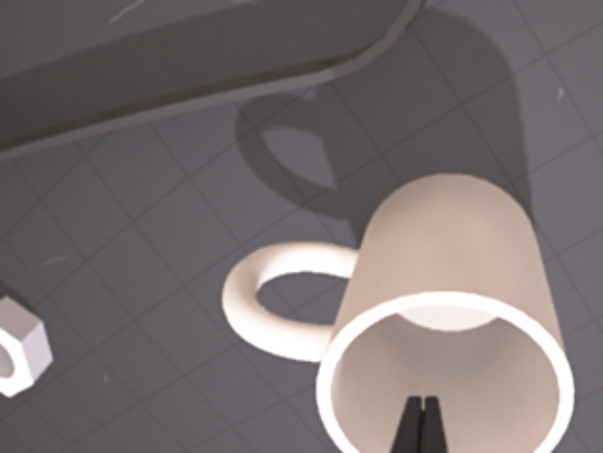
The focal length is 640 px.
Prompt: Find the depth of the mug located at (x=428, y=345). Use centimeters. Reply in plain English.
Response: I'd estimate 23 cm.

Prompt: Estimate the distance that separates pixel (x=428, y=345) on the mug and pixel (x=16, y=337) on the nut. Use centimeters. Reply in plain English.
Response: About 18.7 cm apart.

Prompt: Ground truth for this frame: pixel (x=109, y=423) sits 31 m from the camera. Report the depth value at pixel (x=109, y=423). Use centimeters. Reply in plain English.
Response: That 31 m doesn't fit this picture. I'd estimate 30.9 cm.

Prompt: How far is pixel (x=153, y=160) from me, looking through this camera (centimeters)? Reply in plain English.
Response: It's 24.5 cm away.

